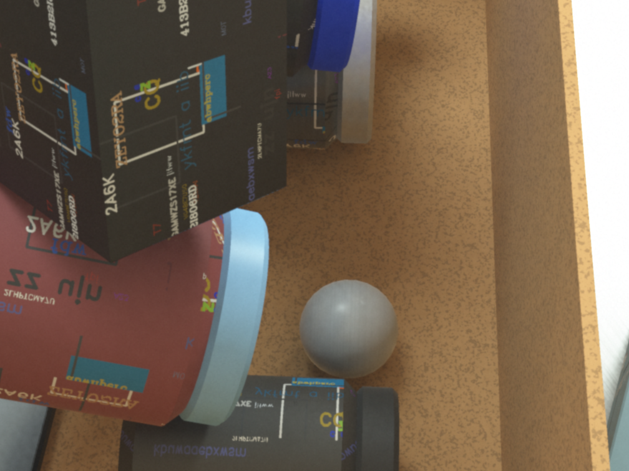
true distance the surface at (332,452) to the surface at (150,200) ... 0.14 m.
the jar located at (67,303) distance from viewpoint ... 0.37 m.
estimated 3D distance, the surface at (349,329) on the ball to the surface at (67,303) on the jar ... 0.14 m.
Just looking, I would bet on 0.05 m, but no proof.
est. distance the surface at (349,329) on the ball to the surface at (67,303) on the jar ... 0.14 m.
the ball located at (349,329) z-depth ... 0.48 m.
